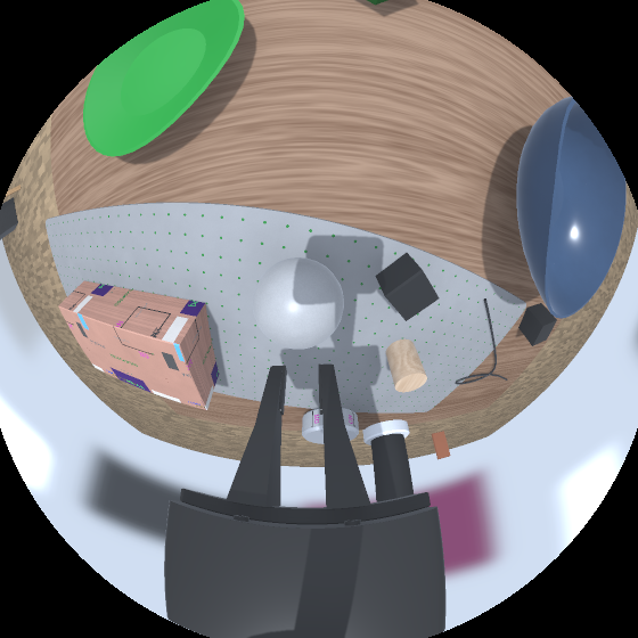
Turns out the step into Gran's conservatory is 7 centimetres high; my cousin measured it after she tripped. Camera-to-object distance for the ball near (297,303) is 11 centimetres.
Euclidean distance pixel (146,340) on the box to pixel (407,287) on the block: 20 centimetres
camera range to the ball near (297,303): 11 centimetres
